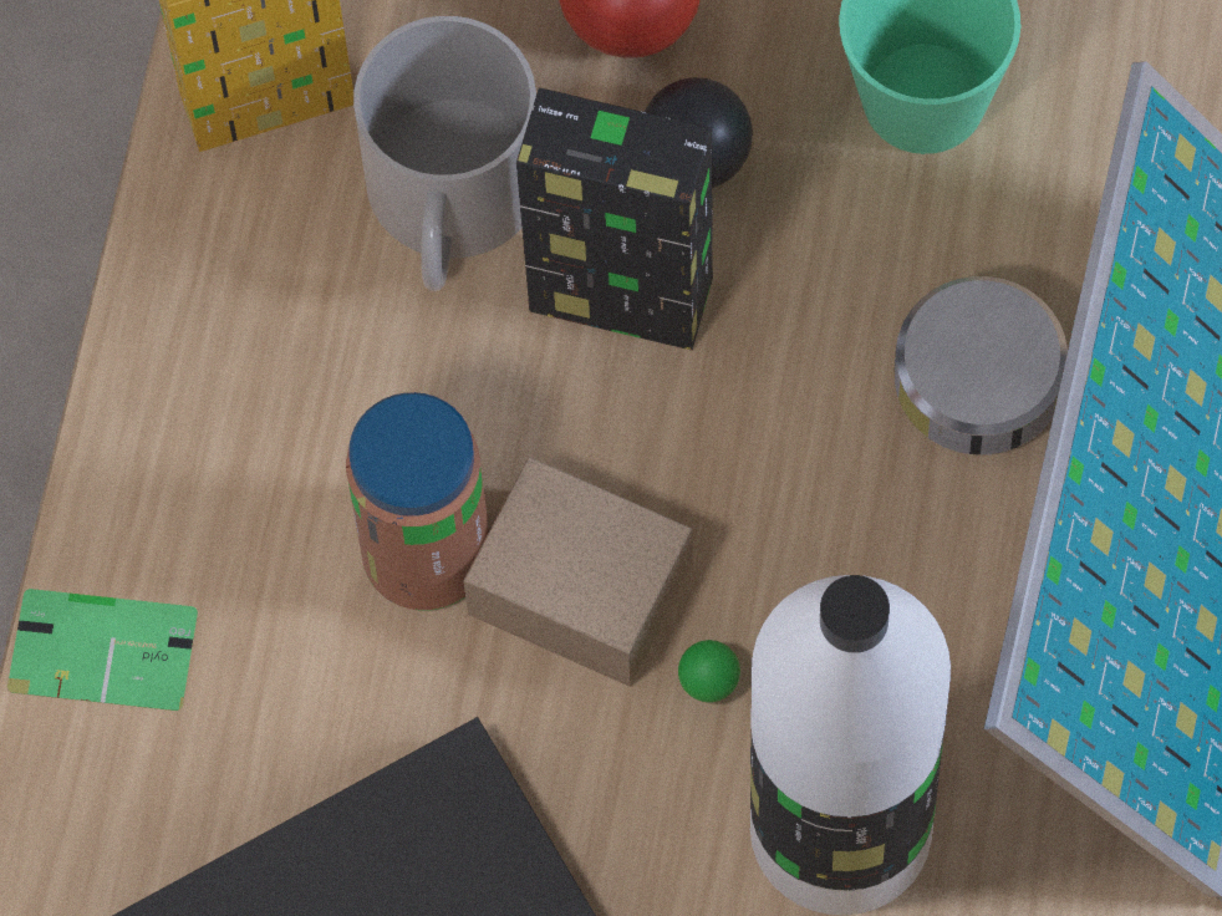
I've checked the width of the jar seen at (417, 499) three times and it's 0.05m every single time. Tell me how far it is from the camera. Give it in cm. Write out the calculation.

True size = 5.0 cm, as given
Edges: (353, 513), (483, 489)
Size in pixels = √((483 − 353)² + (513 − 489)²) = 132 px
Focal length ≈ 5380 px
Distance from the camera = focal length × true size ÷ size in pixels = 5380 × 5.0 ÷ 132 = 203.8 cm
